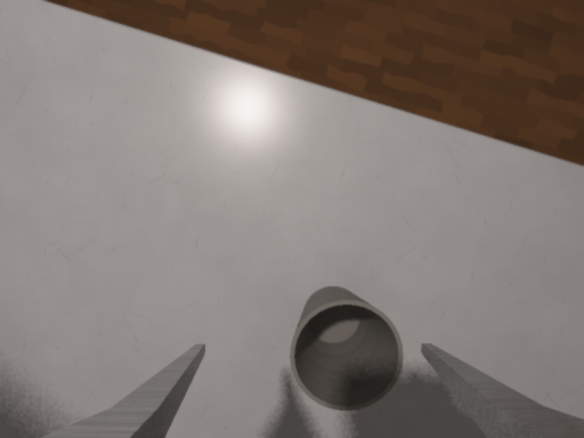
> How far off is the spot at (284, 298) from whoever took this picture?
Approximately 36.6 centimetres.
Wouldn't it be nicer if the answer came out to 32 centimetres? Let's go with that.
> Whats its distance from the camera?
Approximately 36.6 centimetres.
